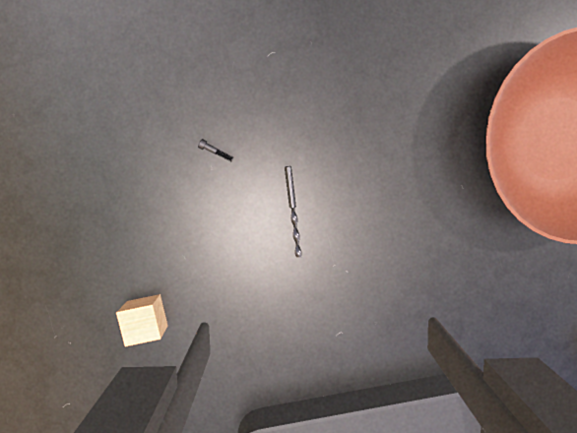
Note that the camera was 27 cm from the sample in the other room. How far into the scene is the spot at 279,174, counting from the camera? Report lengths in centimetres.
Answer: 45 cm
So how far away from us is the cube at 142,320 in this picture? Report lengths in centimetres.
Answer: 42.8 cm
